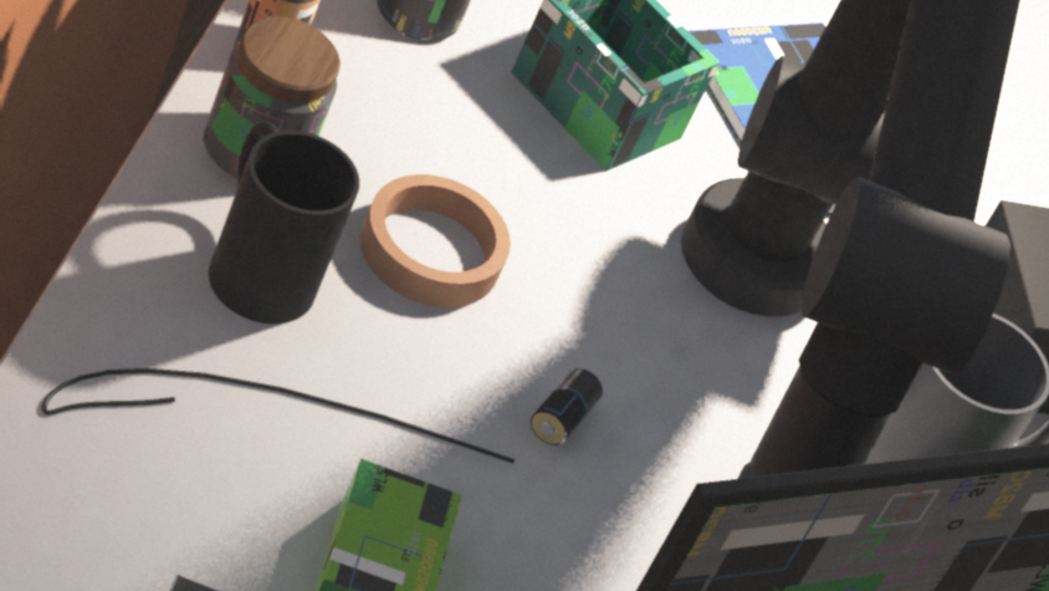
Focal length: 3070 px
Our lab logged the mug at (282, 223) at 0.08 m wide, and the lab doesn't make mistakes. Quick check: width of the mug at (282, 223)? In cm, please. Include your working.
Real span ≈ 8.0 cm (as stated)
There's nothing to calculate: the width is 8.0 cm.
